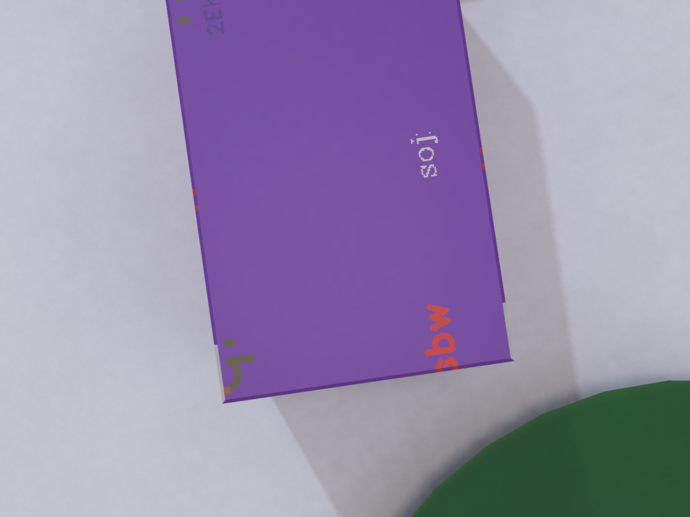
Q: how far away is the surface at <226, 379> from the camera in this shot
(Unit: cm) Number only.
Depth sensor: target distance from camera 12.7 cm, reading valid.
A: 12.7
